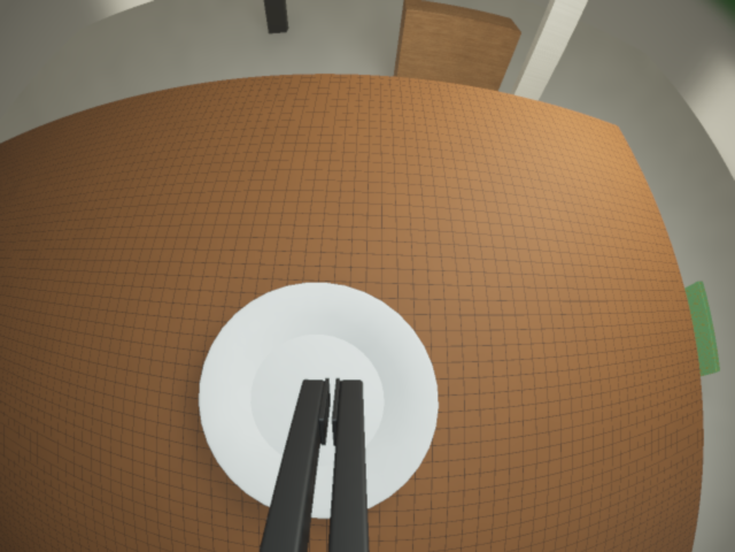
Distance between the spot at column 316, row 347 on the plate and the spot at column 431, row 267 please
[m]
0.14 m
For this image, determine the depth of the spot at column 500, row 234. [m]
0.35 m
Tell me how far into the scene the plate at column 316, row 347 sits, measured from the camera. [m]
0.28 m
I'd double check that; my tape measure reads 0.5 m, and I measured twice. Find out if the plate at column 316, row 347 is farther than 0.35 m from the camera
yes
